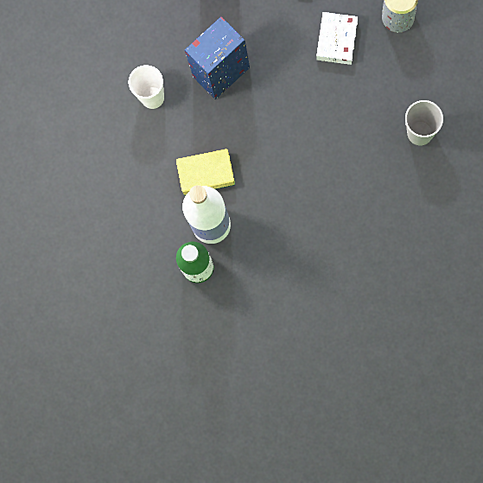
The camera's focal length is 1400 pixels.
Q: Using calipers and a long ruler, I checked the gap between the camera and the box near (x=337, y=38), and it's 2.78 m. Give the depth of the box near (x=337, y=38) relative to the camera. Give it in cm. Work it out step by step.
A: Depth ≈ 278.0 cm (from the question)
There's nothing to calculate: the depth is 278.0 cm.
